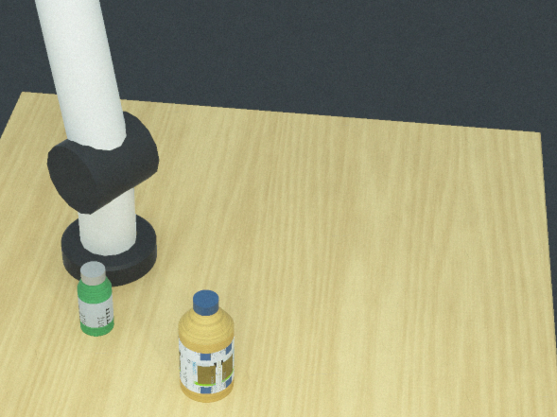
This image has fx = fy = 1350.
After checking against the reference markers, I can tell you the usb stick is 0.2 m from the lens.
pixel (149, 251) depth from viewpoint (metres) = 1.75
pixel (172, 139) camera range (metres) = 2
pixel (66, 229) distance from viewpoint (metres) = 1.78
